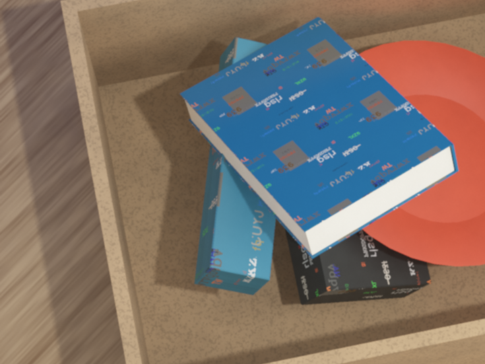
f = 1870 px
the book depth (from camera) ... 1.32 meters.
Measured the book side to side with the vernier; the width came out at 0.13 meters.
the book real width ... 0.13 meters.
